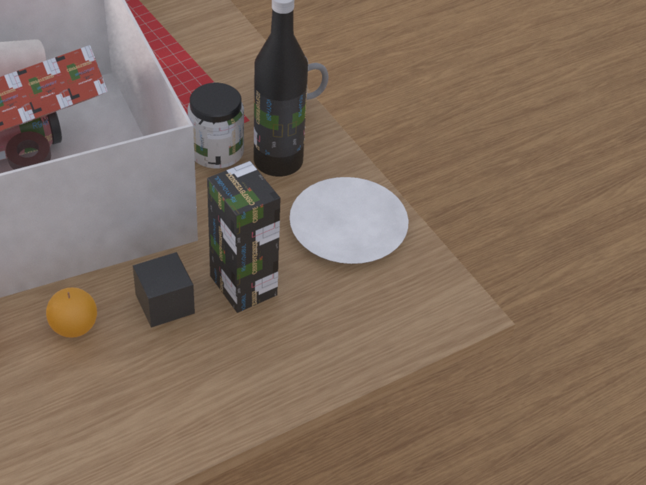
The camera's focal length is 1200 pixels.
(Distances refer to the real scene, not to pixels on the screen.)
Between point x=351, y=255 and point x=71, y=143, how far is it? 0.48 m
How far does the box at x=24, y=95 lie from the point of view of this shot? 1.56 m
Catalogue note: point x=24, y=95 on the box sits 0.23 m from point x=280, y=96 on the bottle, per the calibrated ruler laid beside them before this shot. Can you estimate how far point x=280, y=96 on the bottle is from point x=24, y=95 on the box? 0.23 m
